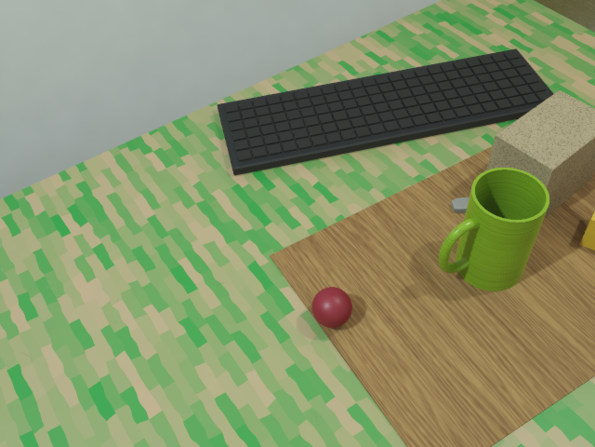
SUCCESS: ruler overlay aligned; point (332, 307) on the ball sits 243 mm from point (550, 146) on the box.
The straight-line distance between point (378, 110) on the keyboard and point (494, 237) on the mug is 252 mm.
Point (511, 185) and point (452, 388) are 177 mm apart.
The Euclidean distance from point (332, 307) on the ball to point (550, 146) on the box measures 243 mm.
